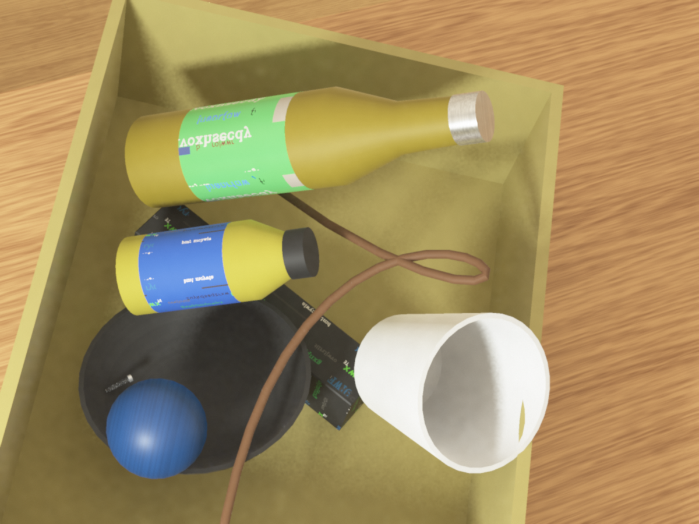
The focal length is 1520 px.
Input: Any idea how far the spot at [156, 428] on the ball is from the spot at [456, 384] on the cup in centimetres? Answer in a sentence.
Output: Taking depth into account, the spot at [156, 428] on the ball and the spot at [456, 384] on the cup are 19.8 centimeters apart.
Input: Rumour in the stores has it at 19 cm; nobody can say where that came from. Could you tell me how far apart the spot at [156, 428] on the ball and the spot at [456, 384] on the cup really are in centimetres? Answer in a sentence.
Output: The straight-line distance between the spot at [156, 428] on the ball and the spot at [456, 384] on the cup is 19.8 centimeters.
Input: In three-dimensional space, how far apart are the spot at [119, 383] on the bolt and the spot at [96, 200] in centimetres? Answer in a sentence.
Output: The Euclidean distance from the spot at [119, 383] on the bolt to the spot at [96, 200] measures 15.9 centimeters.
